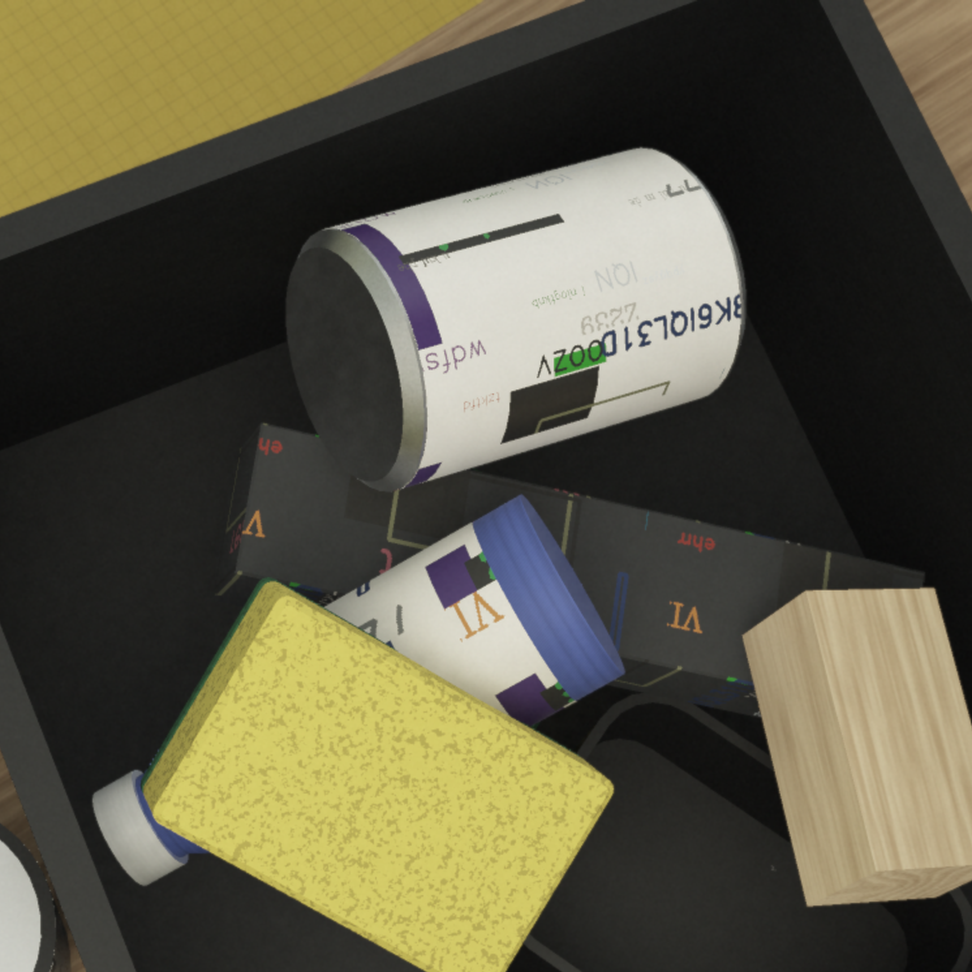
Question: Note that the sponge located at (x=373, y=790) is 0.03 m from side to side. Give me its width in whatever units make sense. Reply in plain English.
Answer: 0.03 m wide.

